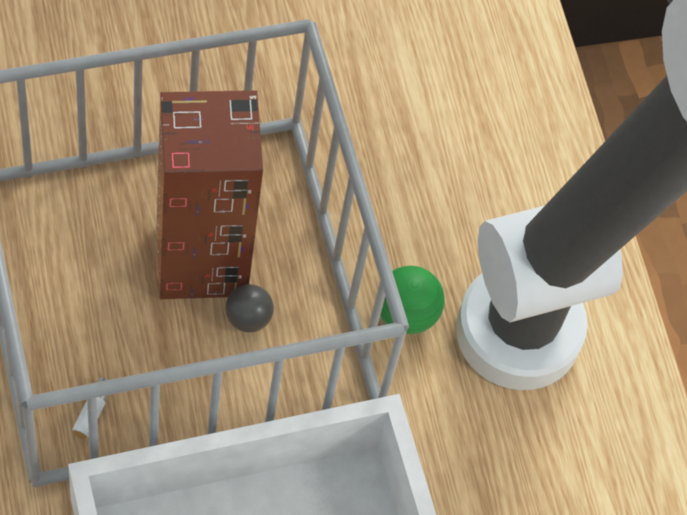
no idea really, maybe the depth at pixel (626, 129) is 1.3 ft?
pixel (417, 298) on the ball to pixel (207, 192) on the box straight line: 0.7 ft
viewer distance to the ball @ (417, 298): 5.2 ft
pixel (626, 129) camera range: 4 ft
